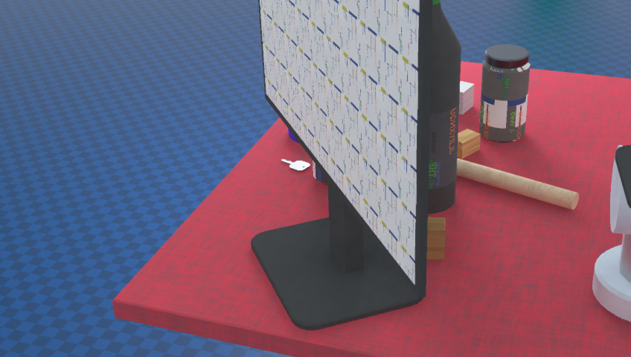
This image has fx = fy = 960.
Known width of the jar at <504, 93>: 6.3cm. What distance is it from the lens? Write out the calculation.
Real span ≈ 6.3 cm (from the question)
Opposite edges: (481, 92), (527, 94)
Span in pixels = √((527 − 481)² + (94 − 92)²) = 46 px
Distance from the camera = focal length × real span / span in pixels = 960 × 6.3 / 46 = 131.5 cm
